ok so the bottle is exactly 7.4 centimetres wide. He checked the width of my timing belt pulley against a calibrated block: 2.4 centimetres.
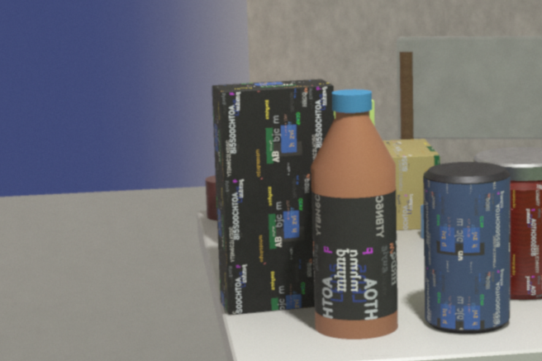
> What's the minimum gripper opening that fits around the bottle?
7.4 centimetres, as you mentioned.
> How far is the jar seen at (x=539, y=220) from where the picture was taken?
That's 146.8 centimetres.
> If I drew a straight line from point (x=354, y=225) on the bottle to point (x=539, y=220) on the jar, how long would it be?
I get 20.7 centimetres.
